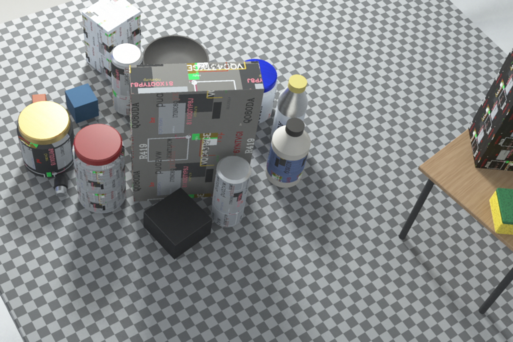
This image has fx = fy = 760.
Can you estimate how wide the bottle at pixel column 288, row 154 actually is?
62 millimeters.

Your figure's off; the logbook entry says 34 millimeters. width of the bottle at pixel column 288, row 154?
34 millimeters.

